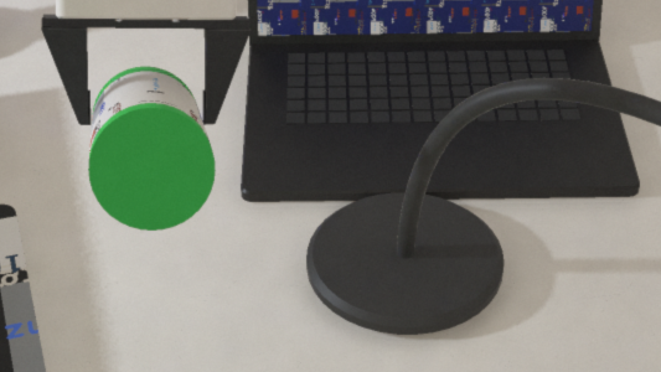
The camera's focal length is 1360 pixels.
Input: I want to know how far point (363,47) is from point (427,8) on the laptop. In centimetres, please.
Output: about 7.1 cm
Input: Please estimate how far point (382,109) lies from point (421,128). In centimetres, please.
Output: about 4.3 cm
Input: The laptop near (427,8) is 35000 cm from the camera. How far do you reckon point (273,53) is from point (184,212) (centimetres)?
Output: about 56.1 cm
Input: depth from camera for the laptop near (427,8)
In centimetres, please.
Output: Roughly 129.7 cm. The 35000 cm figure must have the wrong number or unit.
